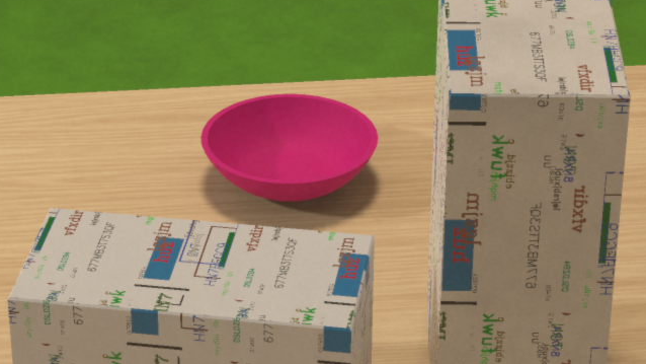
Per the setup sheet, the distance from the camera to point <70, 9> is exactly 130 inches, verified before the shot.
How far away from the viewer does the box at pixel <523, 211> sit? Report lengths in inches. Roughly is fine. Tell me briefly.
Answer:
Depth: 36 inches.
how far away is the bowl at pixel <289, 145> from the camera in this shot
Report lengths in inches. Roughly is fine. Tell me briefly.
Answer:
Depth: 46 inches.
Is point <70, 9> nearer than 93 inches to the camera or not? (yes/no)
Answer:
no
